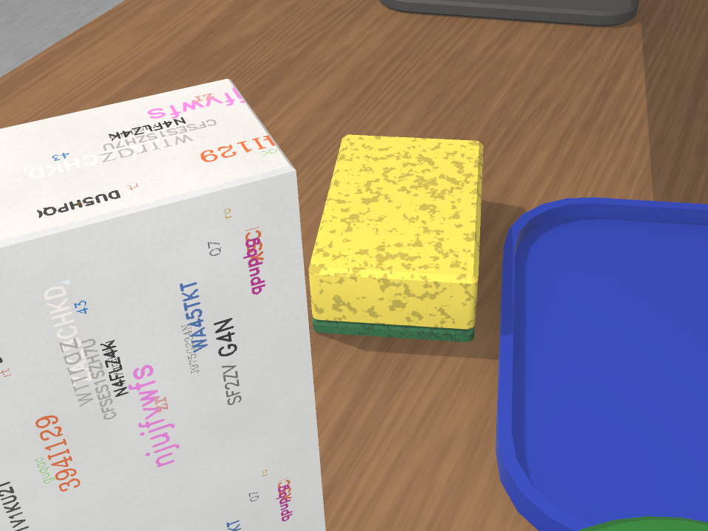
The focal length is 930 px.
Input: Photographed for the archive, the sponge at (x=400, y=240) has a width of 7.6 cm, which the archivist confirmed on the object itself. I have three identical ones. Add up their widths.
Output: 22.8 cm
